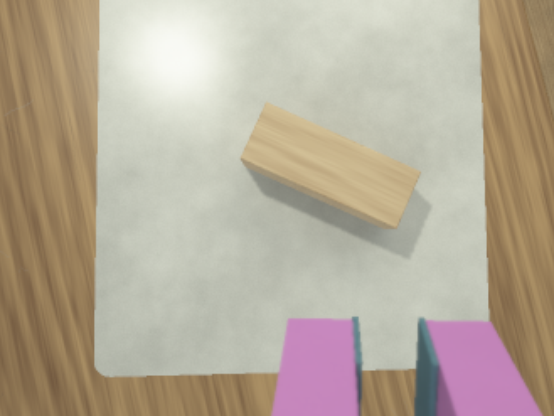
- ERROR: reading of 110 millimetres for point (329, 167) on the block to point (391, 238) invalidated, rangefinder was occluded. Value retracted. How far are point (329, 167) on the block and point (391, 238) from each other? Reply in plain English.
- I'd say 78 millimetres.
